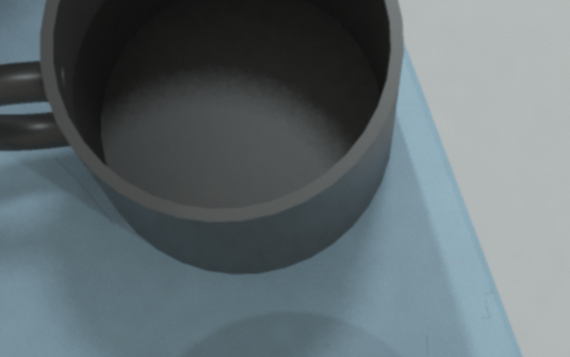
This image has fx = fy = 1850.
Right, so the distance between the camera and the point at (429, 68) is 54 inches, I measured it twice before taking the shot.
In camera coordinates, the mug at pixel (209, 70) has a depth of 19.9 inches.
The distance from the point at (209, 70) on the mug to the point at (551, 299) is 34.2 inches.
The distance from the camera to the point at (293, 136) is 19.7 inches.
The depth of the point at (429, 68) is 54 inches.
